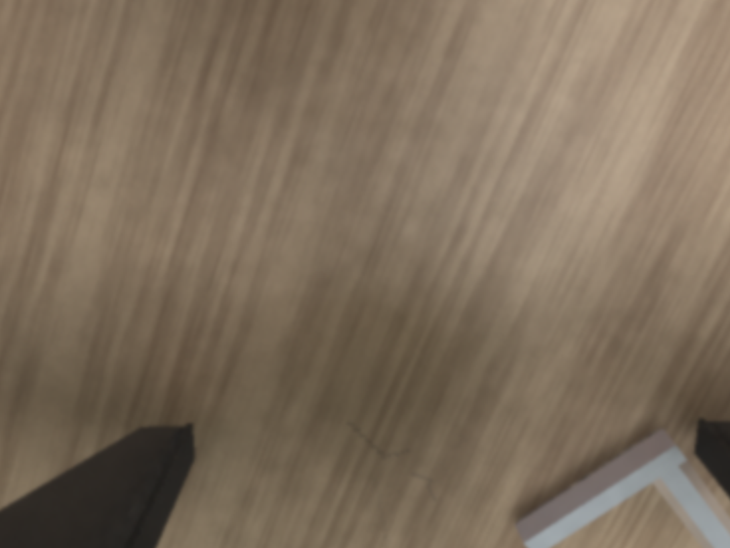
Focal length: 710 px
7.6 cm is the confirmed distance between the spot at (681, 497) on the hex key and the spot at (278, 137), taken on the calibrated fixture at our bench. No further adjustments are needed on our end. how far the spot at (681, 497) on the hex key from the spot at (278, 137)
7.6 cm.
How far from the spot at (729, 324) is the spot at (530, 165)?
3.7 cm.
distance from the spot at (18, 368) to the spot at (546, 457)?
7.7 cm.
